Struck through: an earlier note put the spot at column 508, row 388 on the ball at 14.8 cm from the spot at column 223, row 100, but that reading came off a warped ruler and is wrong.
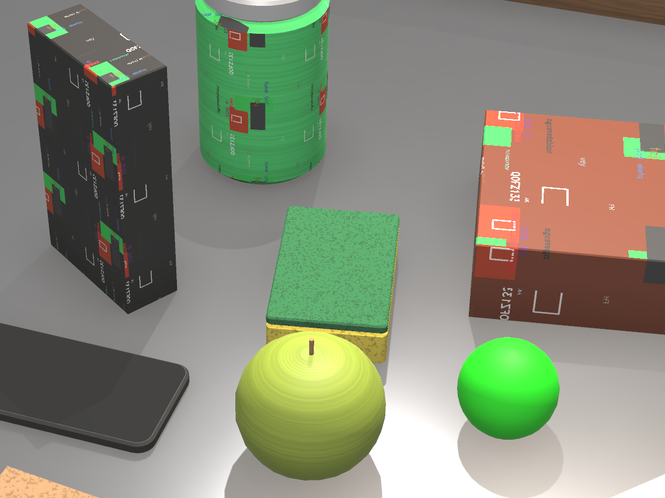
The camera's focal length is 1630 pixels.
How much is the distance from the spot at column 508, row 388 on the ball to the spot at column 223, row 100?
29.9 cm
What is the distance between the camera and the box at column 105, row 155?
92.6 cm
